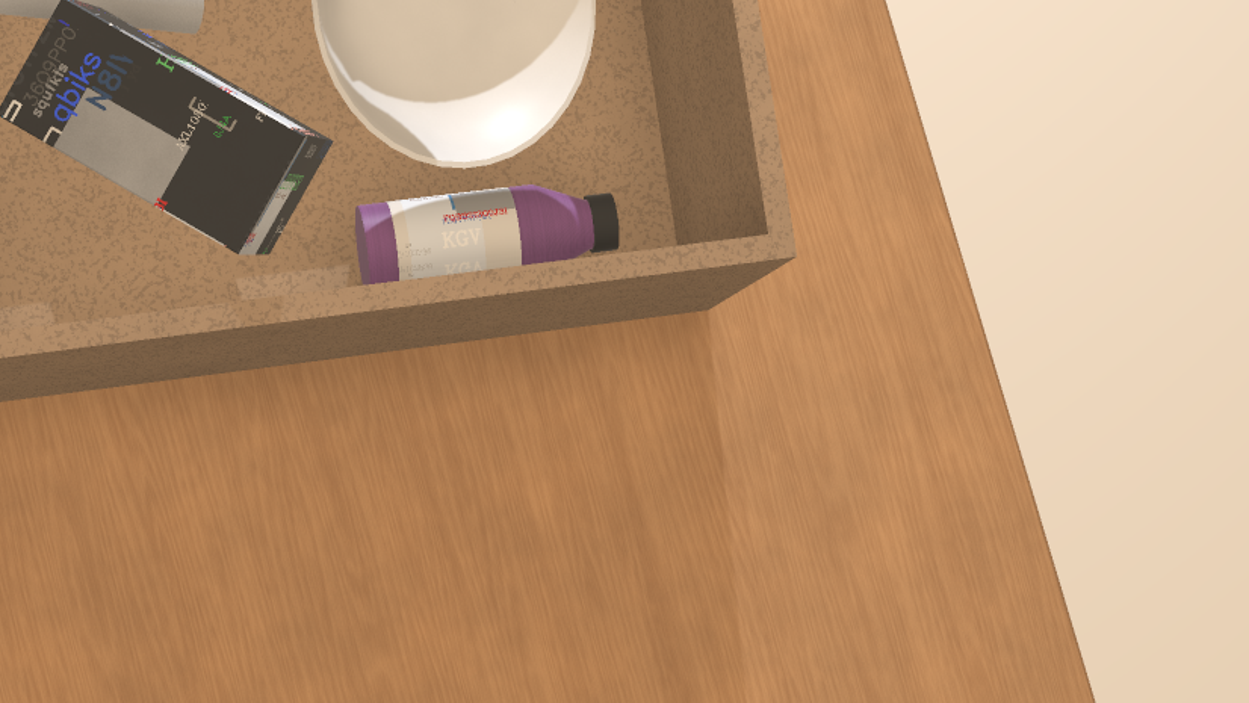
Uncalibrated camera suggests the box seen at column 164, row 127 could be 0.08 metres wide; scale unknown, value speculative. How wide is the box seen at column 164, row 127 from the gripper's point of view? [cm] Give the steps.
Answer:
Depth ~ 157.6 cm
Edge pixels: (128, 190), (200, 65)
Size in pixels = sqrt((200 - 128)**2 + (190 - 65)**2) = 144 px
Focal length ~ 3470 px
Actual size = depth * size in pixels / focal length = 157.6 * 144 / 3470 = 6.5 cm
